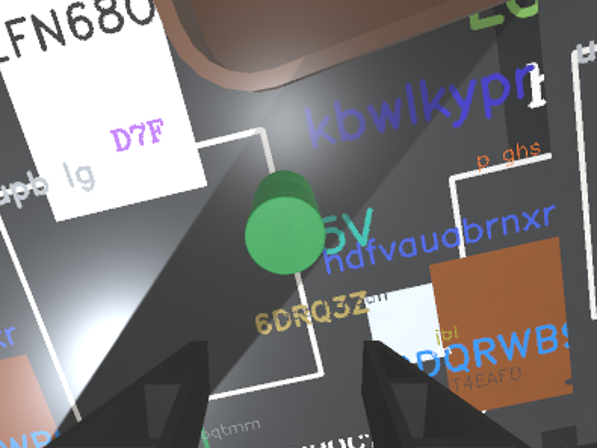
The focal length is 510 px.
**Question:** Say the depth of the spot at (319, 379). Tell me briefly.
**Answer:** About 32.8 cm from the camera.

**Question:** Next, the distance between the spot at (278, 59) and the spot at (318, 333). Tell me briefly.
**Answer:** About 16.5 cm apart.

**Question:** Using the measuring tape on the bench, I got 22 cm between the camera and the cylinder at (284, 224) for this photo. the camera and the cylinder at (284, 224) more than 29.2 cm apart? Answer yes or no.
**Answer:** No.

